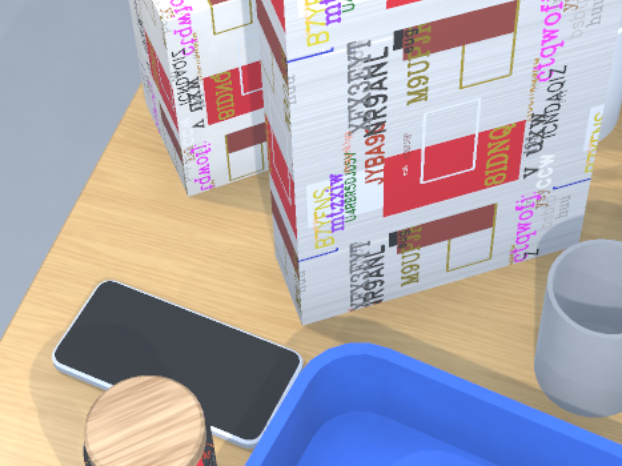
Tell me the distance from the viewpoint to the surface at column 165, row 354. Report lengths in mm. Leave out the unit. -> 966
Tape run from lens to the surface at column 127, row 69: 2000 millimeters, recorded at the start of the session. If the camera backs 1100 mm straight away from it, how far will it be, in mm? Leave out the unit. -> 3100
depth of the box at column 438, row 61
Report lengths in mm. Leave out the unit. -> 823
